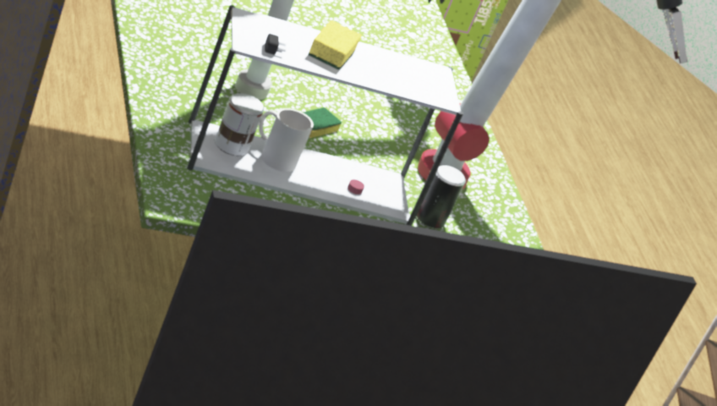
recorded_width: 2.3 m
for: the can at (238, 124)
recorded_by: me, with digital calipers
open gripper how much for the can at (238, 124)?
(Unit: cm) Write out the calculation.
2.3 m can't be right, so I'll go by the picture.
Depth ≈ 338.3 cm
Edge pixels: (222, 118), (256, 131)
Span in pixels = √((256 - 222)² + (131 - 118)²) = 36 px
Focal length ≈ 1670 px
Actual span = depth × span in pixels / focal length = 338.3 × 36 / 1670 = 7.3 cm
